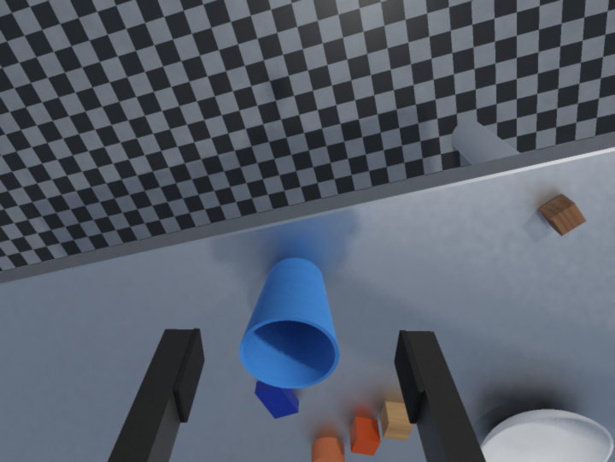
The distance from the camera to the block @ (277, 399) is 42.3 centimetres.
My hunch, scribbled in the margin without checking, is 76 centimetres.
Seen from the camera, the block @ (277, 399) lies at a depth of 42.3 centimetres.
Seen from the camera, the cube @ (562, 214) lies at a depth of 29.8 centimetres.
